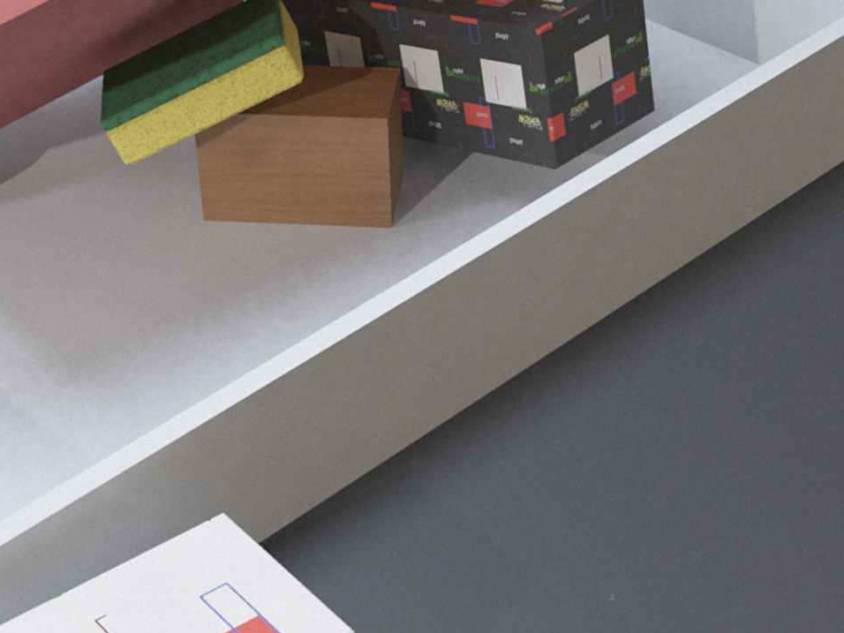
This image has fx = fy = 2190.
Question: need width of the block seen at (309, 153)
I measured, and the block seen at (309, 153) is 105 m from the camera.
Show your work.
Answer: 105 m can't be right, so I'll go by the picture.
Distance ≈ 105.4 cm
Edges: (195, 142), (401, 148)
Size in pixels = √((401 - 195)² + (148 - 142)²) = 206 px
Actual size = distance × size in pixels / focal length = 105.4 × 206 / 2190 = 9.9 cm
